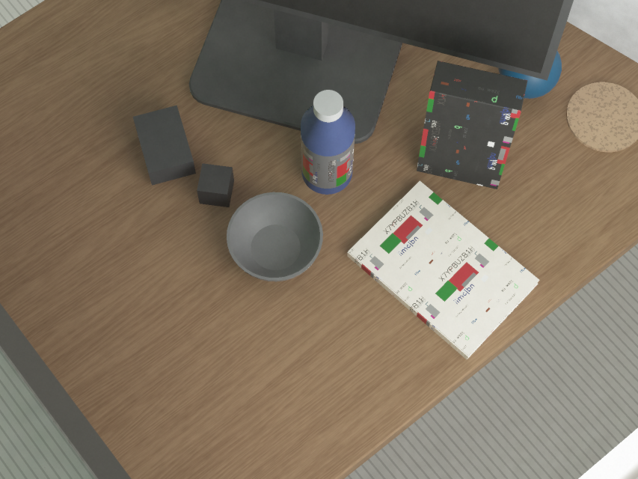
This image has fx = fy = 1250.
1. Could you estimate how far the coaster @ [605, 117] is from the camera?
1.42 m
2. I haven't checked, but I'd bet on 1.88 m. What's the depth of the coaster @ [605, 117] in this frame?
1.42 m
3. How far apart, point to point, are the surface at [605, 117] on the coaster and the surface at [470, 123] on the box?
0.23 m
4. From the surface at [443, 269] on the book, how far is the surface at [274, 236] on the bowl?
0.19 m
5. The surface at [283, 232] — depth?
1.36 m
